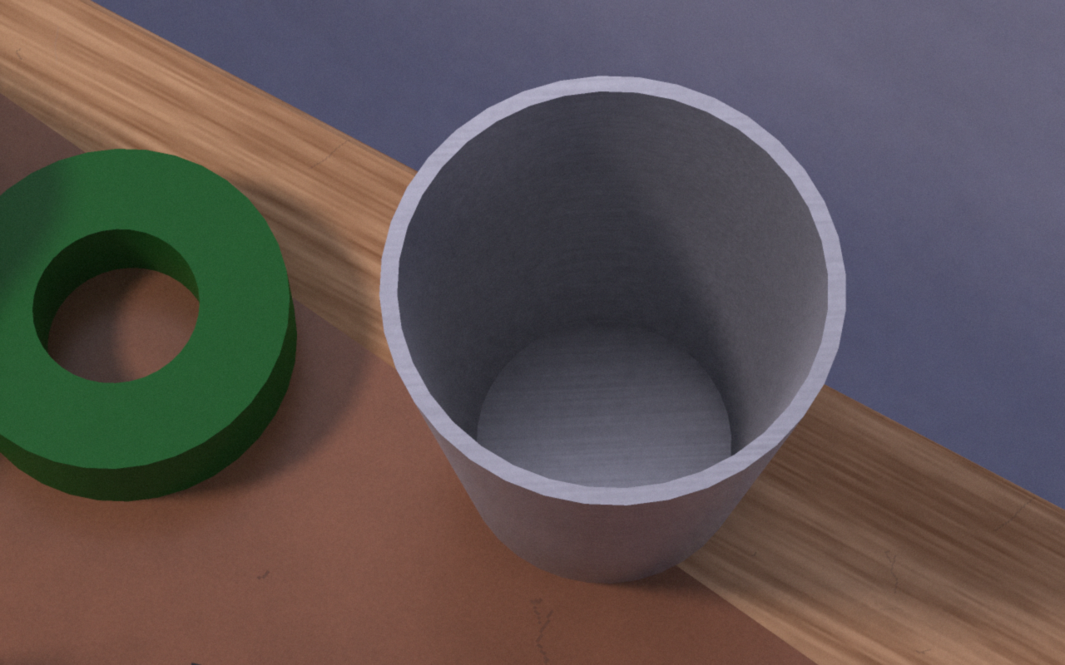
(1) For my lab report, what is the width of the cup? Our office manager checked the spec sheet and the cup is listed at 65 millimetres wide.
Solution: 65 millimetres
